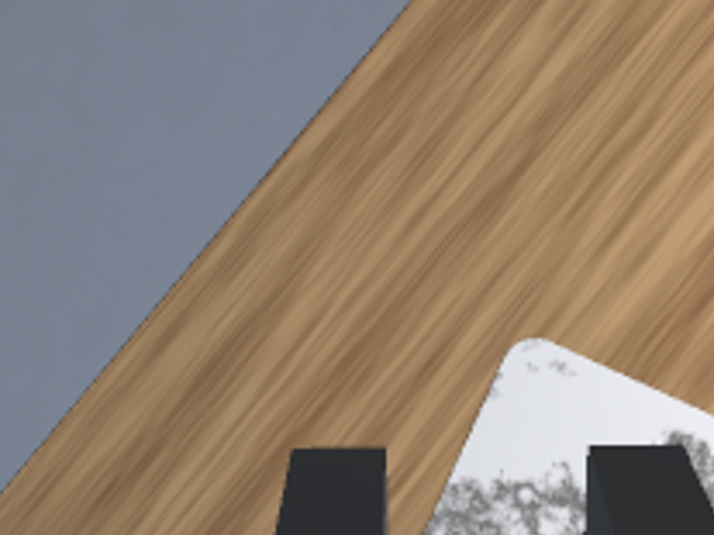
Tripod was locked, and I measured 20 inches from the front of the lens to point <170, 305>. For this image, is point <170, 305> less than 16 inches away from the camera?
No
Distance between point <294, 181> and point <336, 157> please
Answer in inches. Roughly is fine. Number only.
1
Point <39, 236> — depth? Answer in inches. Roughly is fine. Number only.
59
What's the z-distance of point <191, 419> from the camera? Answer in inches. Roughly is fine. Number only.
19
